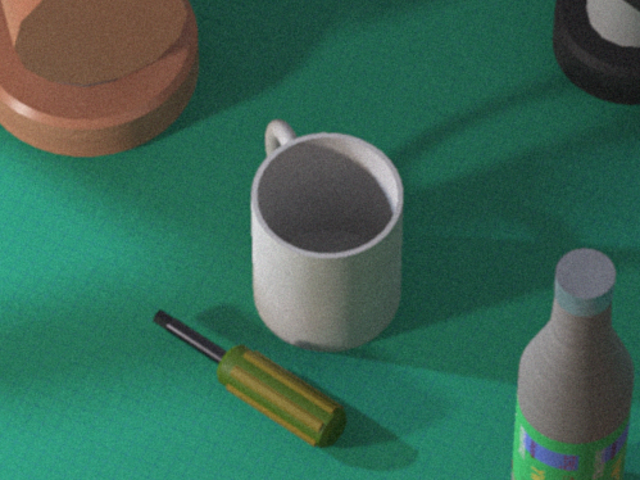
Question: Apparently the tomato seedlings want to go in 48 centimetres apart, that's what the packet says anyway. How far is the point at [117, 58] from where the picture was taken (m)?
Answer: 2.49 metres

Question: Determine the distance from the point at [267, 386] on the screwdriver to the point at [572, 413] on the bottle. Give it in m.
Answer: 0.22 metres

